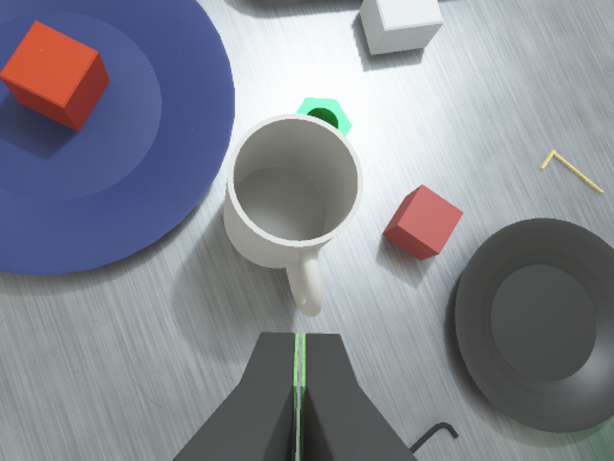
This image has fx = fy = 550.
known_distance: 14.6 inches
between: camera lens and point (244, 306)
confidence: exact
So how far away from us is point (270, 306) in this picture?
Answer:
It's 14.7 inches away.
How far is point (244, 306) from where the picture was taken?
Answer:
Using the given value, 14.6 inches.
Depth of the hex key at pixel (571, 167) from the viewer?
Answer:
That's 16.9 inches.
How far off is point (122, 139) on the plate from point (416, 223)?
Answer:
It comes to 8.1 inches.
